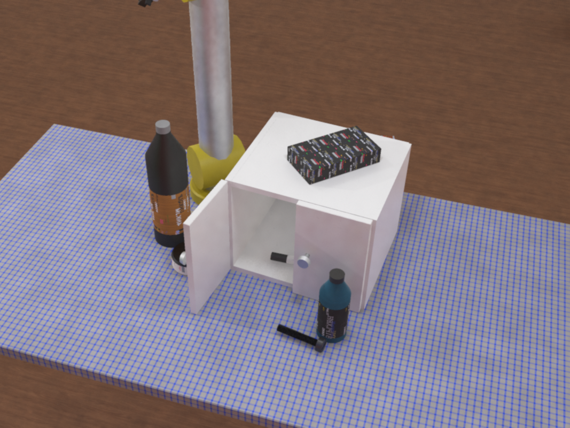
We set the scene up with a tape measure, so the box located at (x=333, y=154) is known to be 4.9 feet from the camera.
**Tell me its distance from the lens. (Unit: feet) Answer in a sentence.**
You said it's 4.9 feet.

